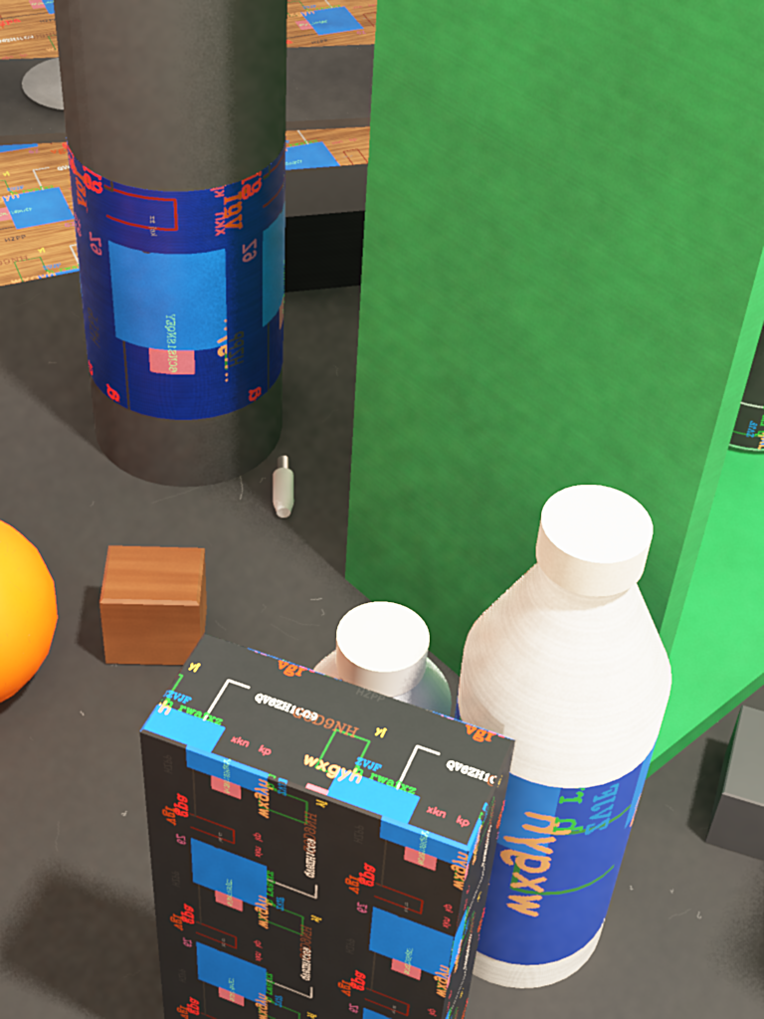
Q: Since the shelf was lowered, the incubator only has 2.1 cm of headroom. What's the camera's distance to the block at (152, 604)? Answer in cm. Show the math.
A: Physical size ≈ 4.2 cm
Edges: (99, 604), (206, 606)
Size in the image = √((206 - 99)² + (606 - 604)²) = 107 px
Focal length ≈ 1540 px
Depth = focal length × physical size / size in the image = 1540 × 4.2 / 107 = 60.4 cm
